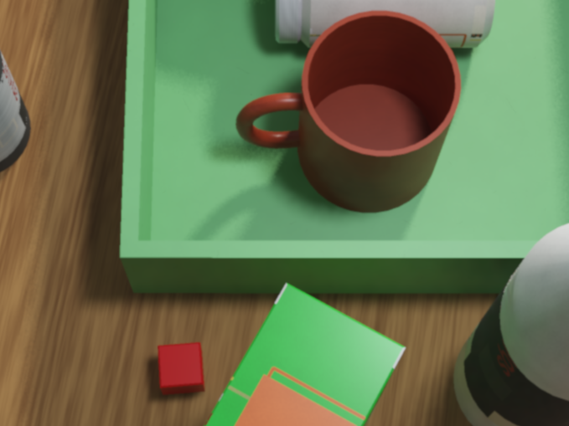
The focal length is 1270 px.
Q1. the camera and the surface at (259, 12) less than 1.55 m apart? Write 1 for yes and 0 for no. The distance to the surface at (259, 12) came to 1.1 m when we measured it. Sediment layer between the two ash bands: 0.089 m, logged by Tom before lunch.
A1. 1

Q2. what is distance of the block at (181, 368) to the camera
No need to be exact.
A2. approx. 0.97 m

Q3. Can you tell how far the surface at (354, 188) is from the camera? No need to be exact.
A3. approx. 0.99 m

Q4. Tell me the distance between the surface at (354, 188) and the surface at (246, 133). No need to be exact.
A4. approx. 0.09 m

